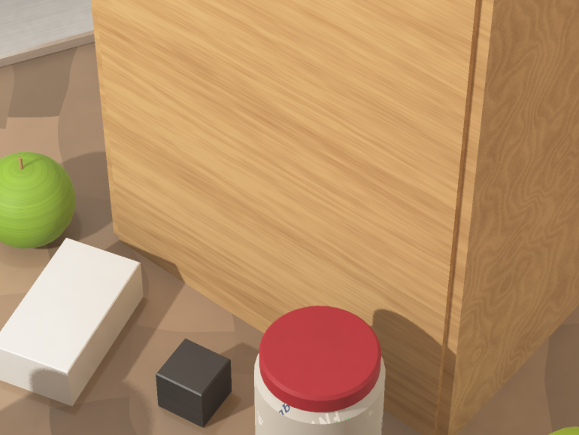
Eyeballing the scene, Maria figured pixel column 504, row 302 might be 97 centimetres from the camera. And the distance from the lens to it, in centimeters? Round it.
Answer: 117 centimetres
